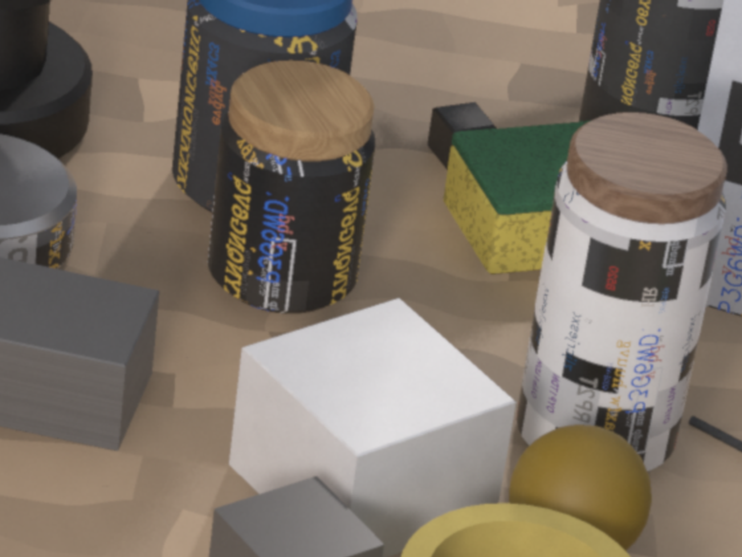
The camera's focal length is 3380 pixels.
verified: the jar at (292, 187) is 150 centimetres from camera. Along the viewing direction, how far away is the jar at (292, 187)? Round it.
150 centimetres

